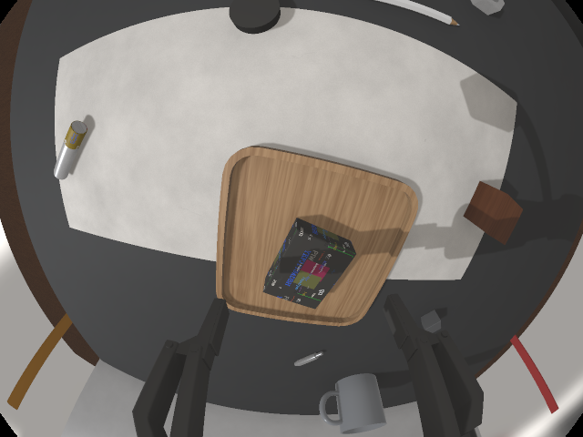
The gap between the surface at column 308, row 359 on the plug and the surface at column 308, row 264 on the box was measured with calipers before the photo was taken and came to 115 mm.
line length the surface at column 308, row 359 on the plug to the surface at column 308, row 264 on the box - 115 mm.
